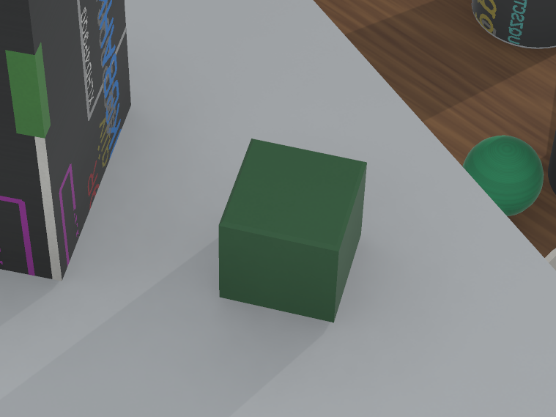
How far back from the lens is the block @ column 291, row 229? 468 millimetres
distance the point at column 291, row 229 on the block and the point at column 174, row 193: 62 millimetres
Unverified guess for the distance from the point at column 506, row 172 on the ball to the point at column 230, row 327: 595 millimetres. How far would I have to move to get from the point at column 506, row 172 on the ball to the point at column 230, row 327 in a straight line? 388 millimetres
